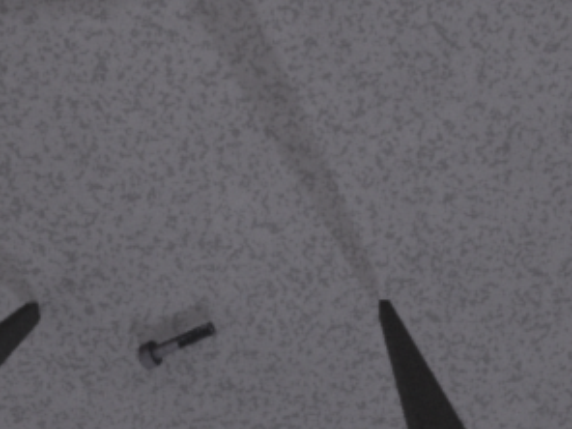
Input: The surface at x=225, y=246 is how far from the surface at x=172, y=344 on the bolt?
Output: 3.2 cm.
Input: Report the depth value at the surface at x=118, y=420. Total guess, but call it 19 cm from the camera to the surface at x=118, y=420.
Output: 18.9 cm.
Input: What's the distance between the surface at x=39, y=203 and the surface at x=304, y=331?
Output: 8.5 cm.
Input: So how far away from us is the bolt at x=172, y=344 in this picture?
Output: 17.5 cm.
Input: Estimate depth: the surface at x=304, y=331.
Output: 18 cm.
